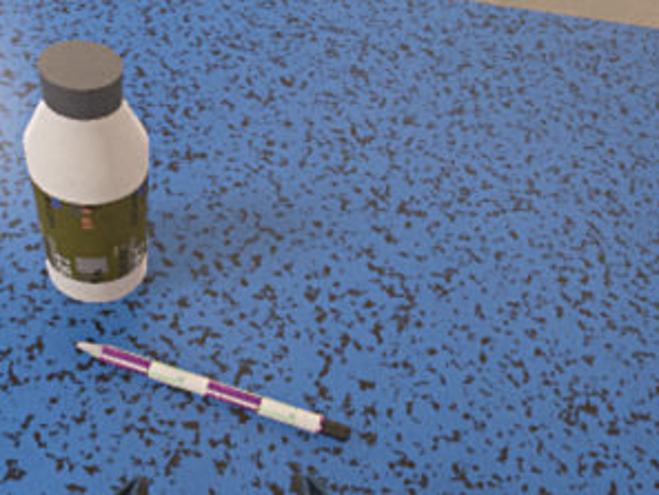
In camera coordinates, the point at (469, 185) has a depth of 41 cm.
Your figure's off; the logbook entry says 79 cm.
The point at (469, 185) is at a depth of 79 cm.
